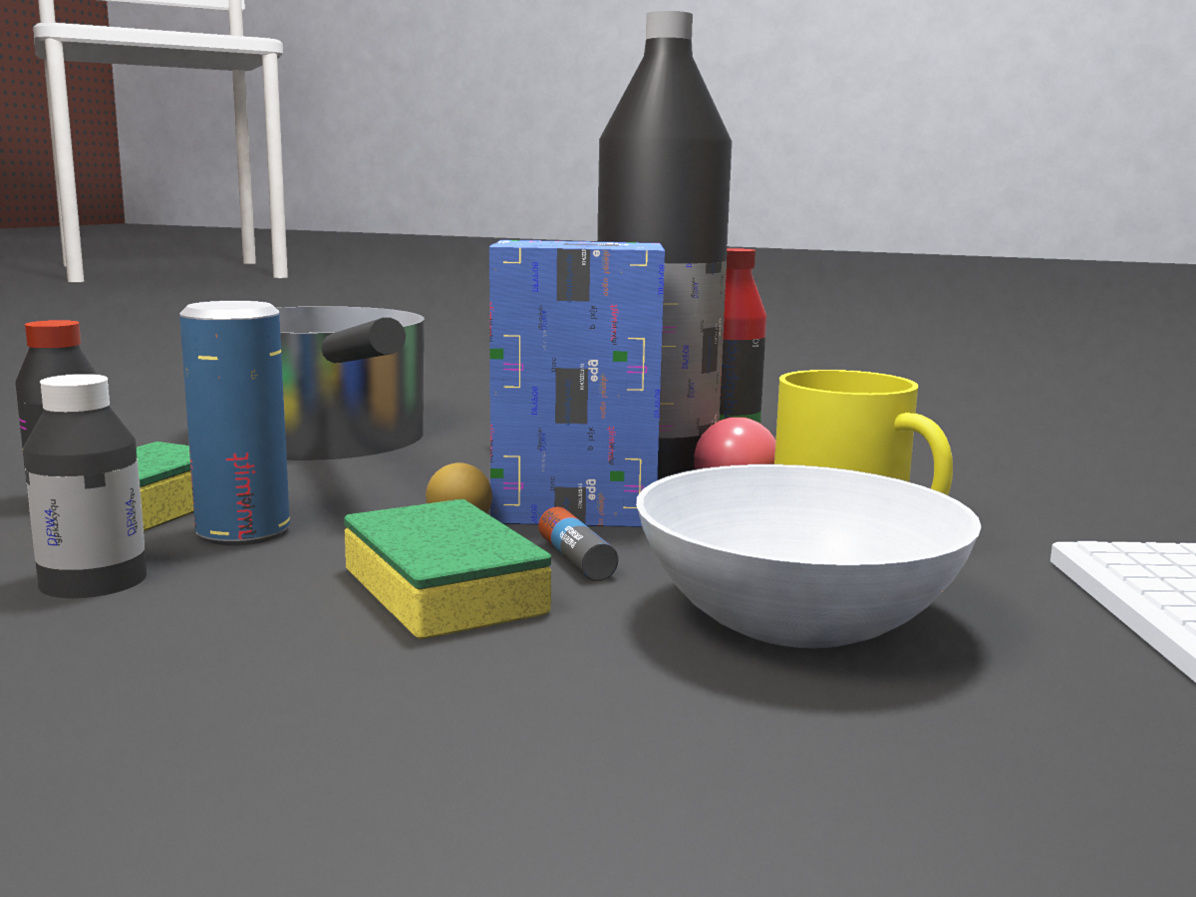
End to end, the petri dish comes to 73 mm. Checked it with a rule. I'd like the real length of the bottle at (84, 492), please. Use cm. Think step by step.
Distance from the camera ≈ 53.9 cm
Edges: (72, 374), (94, 596)
Apparent size = √((94 - 72)² + (596 - 374)²) = 223 px
Focal length ≈ 1090 px
True size = distance from the camera · apparent size / focal length = 53.9 · 223 / 1090 = 11.0 cm
